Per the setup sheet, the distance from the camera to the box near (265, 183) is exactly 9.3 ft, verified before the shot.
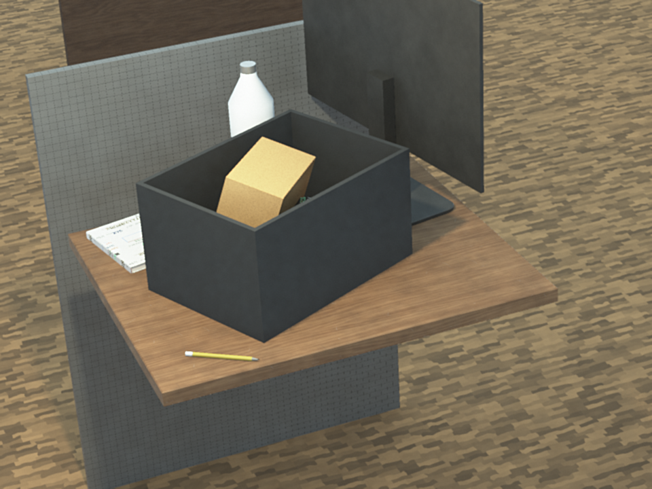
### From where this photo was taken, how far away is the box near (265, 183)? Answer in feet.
9.3

